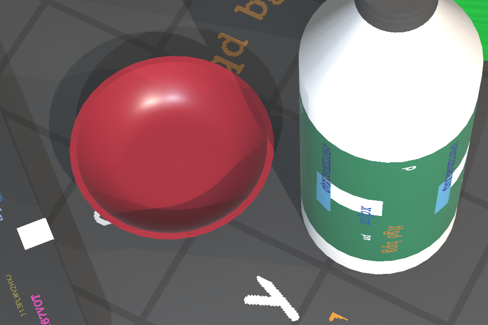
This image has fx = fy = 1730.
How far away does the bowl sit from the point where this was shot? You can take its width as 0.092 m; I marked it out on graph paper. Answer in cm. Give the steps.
True span ≈ 9.2 cm (given)
Edge pixels: (70, 161), (273, 134)
Span in pixels = √((273 − 70)² + (161 − 134)²) = 205 px
Depth = focal length × true span ÷ span in pixels = 1730 × 9.2 ÷ 205 = 77.6 cm
